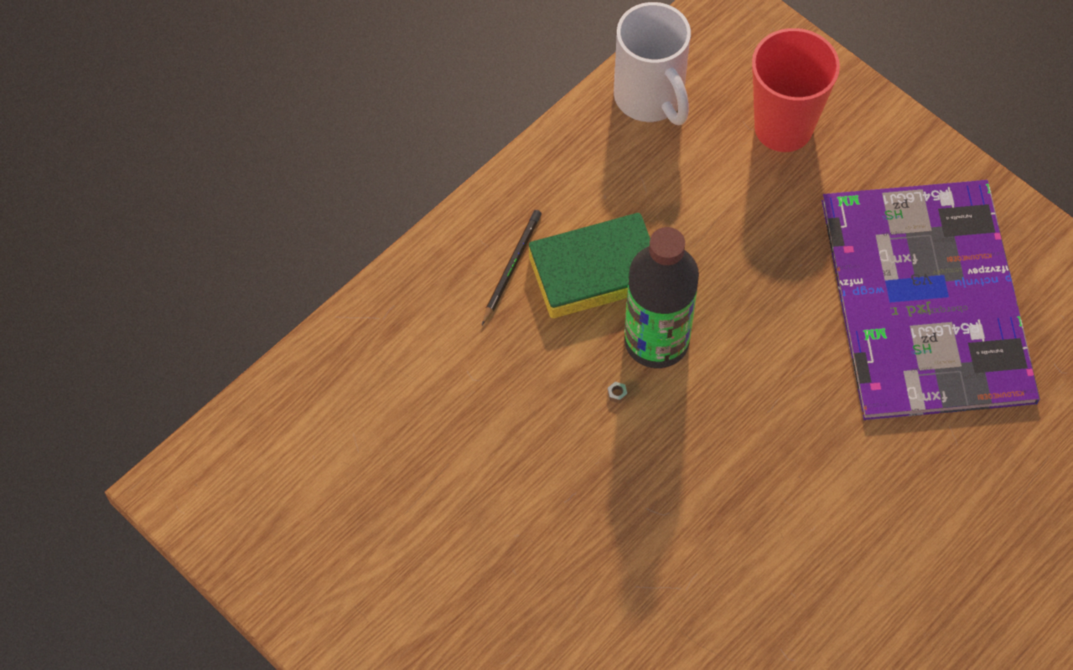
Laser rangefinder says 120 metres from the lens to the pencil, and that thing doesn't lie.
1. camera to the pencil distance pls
That 120 metres doesn't fit this picture. I'd estimate 1.86 metres.
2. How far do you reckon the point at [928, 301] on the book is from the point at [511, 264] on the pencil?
0.39 metres.
